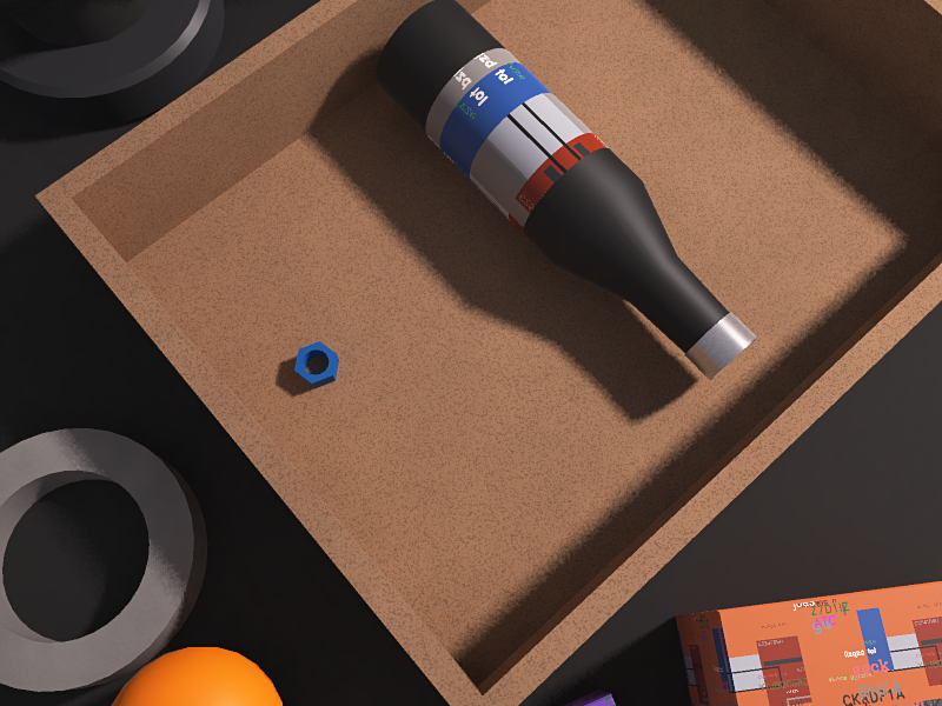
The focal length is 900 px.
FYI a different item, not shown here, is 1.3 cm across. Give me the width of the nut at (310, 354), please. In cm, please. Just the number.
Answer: 2.1
